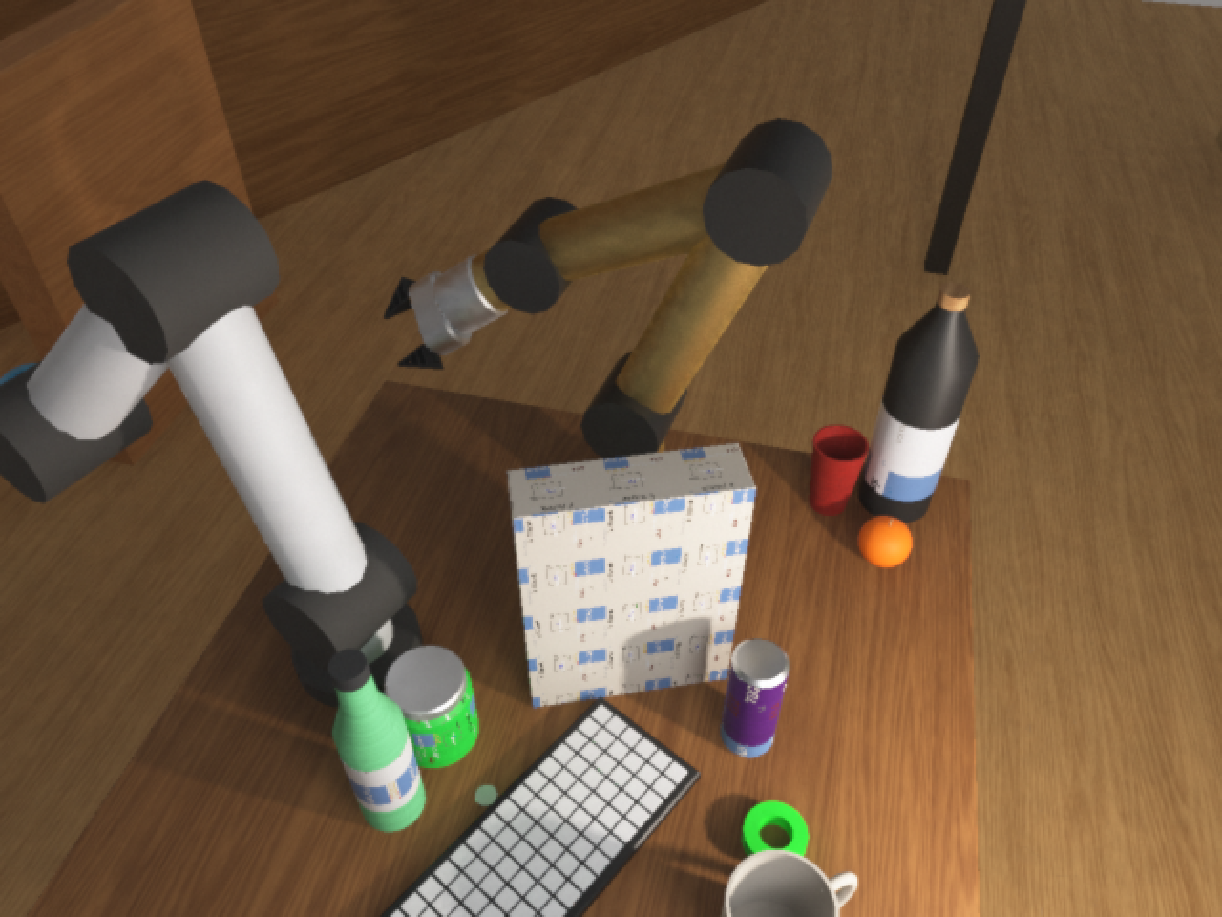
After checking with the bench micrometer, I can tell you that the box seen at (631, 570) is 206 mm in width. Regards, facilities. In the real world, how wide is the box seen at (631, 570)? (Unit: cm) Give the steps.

Real span ≈ 20.6 cm (your figure)
Answer: 20.6 cm
